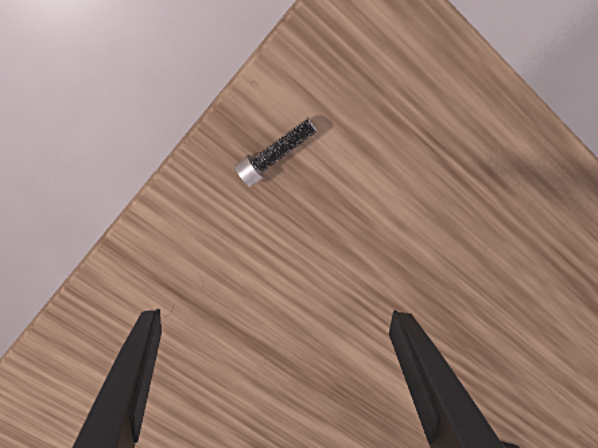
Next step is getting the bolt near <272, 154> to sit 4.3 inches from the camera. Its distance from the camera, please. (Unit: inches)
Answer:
11.6
